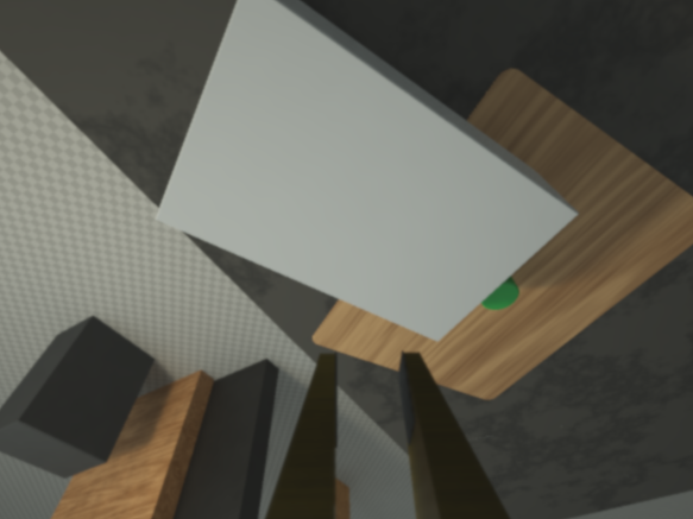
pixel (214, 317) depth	152.6 centimetres
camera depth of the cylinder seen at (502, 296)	30.2 centimetres
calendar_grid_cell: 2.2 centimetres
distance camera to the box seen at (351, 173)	19.8 centimetres
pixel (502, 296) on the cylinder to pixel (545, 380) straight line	18.3 centimetres
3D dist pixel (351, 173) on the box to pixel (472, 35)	11.1 centimetres
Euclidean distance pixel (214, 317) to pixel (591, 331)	139.7 centimetres
